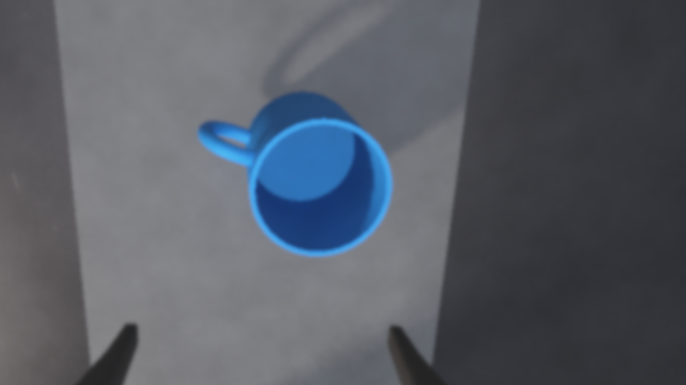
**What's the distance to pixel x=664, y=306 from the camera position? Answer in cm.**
~58.5 cm

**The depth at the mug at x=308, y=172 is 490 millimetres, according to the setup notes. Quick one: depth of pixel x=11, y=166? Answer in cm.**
~45.2 cm

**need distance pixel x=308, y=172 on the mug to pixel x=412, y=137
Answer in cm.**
~8.4 cm

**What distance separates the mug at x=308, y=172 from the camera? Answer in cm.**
49 cm

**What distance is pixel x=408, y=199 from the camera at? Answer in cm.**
~51.6 cm

